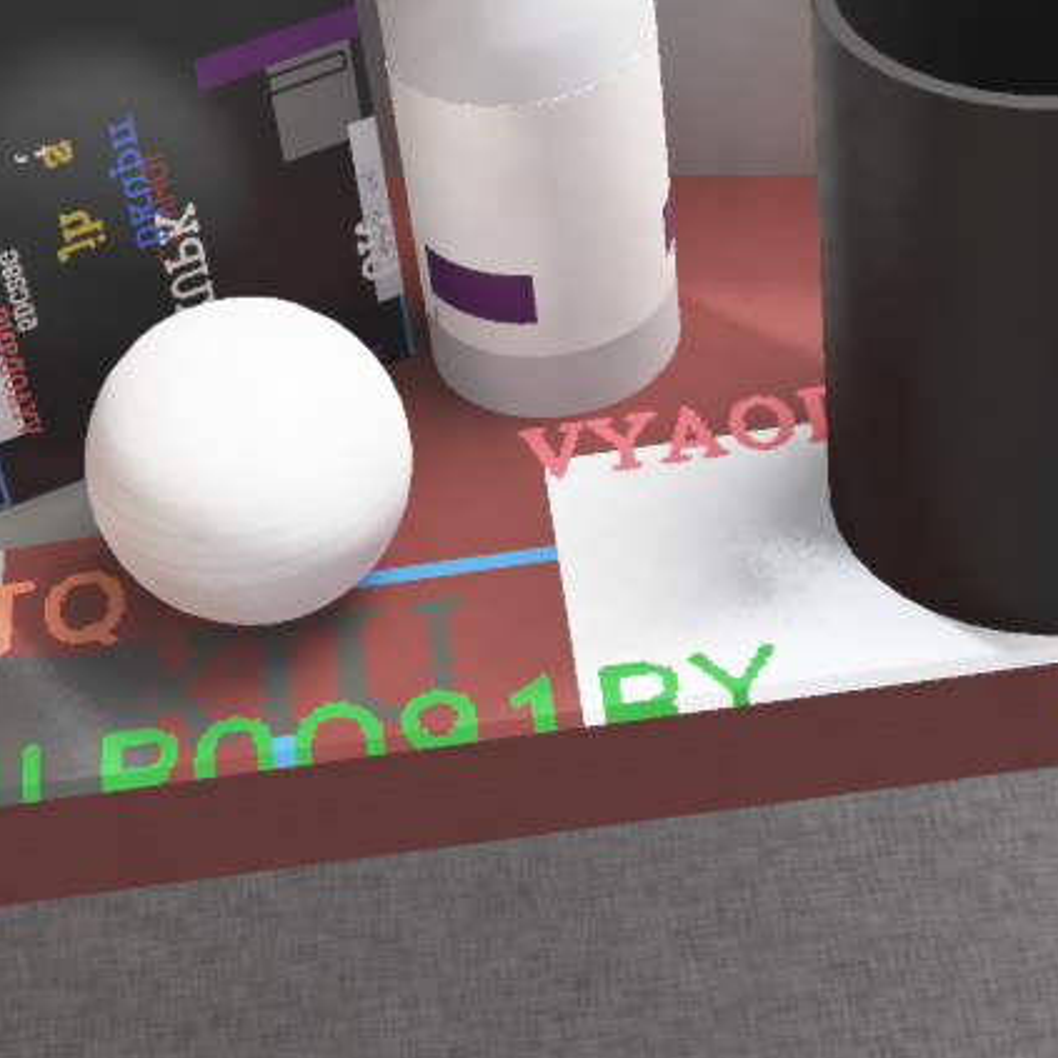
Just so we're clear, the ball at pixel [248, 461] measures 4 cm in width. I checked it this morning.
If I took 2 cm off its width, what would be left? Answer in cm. That would be 2 cm.
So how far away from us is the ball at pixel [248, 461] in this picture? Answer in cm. In camera coordinates, the ball at pixel [248, 461] has a depth of 33 cm.
